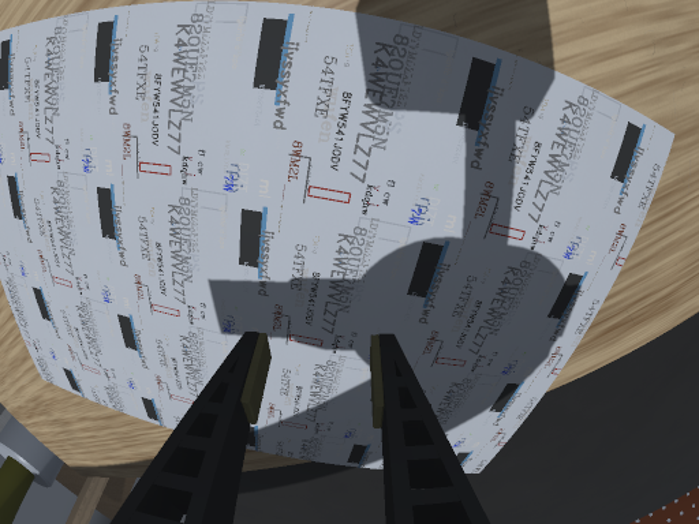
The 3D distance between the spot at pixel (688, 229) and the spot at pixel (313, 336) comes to 16.8 cm.
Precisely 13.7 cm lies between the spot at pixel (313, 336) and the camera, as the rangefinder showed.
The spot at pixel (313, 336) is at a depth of 13.7 cm.
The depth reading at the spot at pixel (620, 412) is 16.5 cm.
